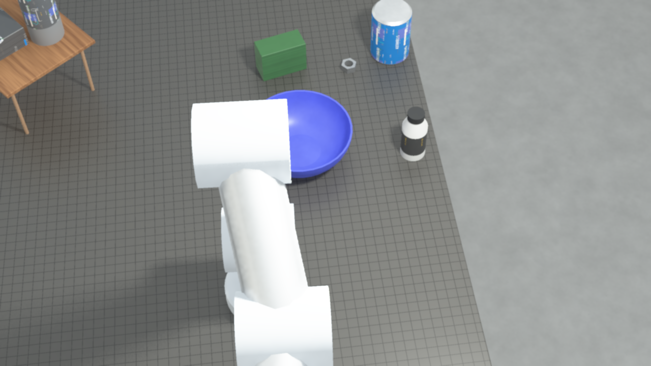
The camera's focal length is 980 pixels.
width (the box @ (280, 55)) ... 0.1 meters
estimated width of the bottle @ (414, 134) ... 0.04 meters
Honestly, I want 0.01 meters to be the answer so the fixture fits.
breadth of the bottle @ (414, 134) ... 0.04 meters
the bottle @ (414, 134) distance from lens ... 1.68 meters
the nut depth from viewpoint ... 1.88 meters
